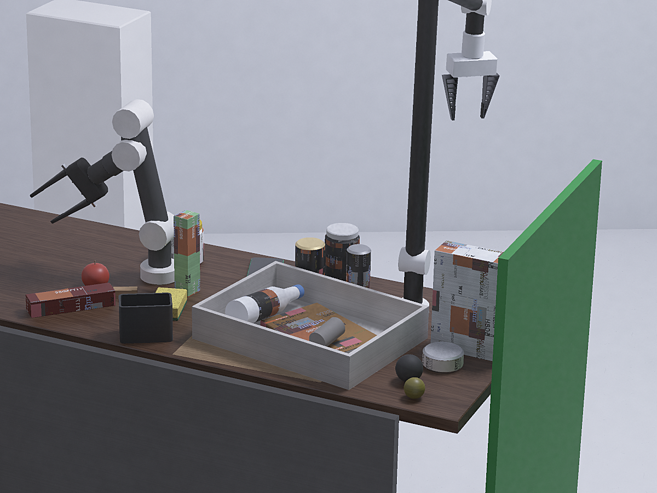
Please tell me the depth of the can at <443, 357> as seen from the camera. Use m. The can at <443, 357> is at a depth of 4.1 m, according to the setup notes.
The answer is 4.1 m.
